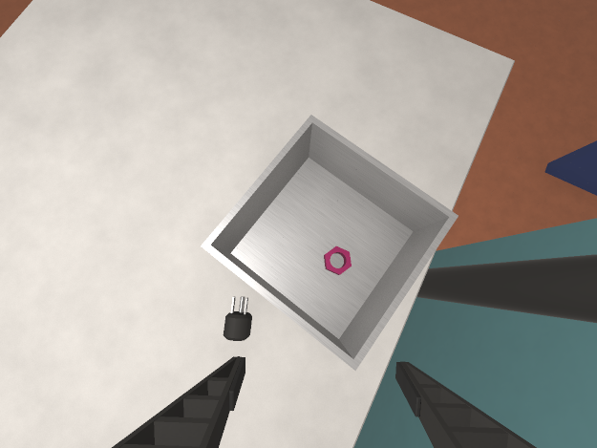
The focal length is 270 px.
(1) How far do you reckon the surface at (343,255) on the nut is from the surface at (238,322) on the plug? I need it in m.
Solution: 0.123 meters
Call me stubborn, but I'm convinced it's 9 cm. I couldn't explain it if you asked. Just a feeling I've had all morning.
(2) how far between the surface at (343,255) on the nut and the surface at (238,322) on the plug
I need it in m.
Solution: 0.123 meters
